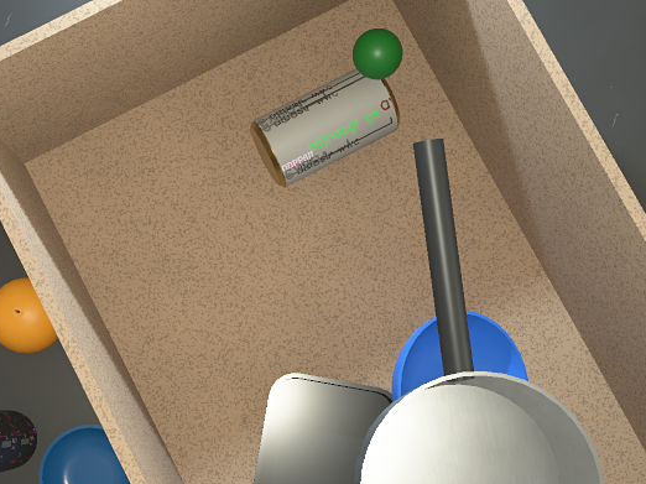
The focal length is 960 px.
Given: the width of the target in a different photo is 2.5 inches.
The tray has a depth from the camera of 34 inches.
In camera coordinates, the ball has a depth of 31 inches.
